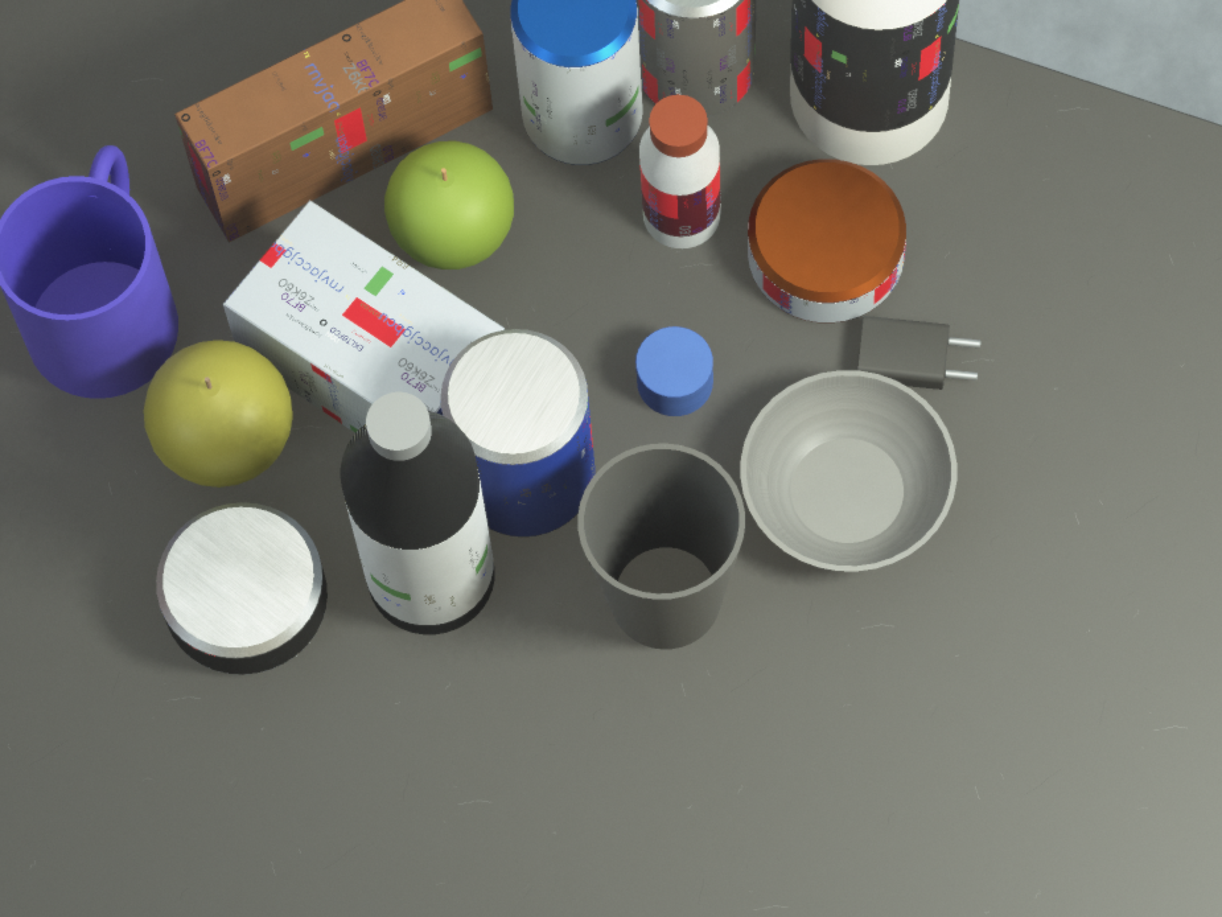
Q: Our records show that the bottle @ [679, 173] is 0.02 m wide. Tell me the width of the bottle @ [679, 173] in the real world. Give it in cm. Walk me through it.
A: Real span = 2.0 cm (your figure)
No estimate is needed, so the answer is 2.0 cm.
